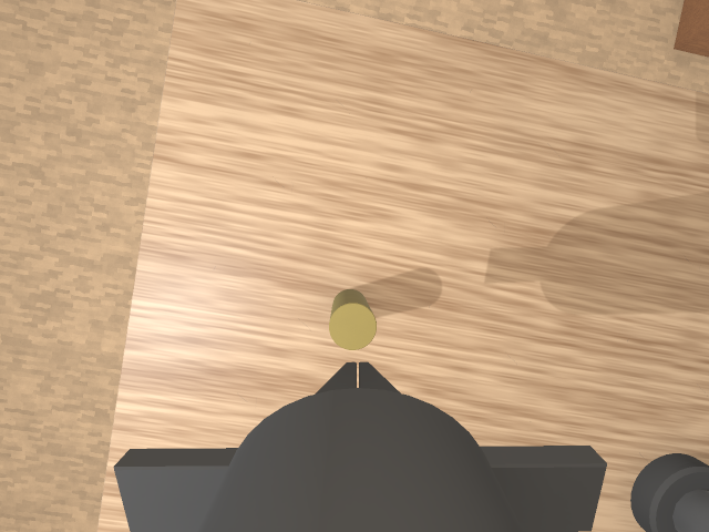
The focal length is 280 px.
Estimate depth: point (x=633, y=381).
Roughly 27 centimetres.
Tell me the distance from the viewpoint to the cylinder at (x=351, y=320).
Roughly 18 centimetres.
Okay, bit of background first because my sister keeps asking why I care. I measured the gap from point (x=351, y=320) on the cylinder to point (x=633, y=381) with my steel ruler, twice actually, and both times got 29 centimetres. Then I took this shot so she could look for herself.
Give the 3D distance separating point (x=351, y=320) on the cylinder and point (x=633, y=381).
29 centimetres.
